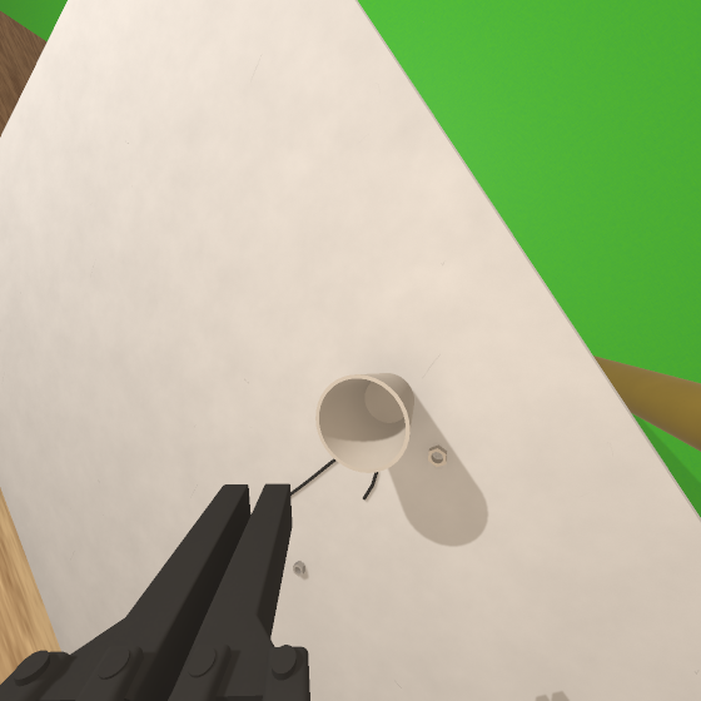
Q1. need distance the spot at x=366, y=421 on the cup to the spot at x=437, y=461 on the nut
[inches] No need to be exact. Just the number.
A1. 3

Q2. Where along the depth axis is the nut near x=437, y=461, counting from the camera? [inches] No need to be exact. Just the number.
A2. 11

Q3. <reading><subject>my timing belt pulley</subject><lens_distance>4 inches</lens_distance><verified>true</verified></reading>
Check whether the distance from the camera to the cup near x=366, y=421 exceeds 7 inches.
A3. Yes.

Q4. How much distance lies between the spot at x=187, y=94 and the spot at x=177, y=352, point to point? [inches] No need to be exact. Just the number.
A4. 13

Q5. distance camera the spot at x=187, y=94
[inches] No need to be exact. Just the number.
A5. 14

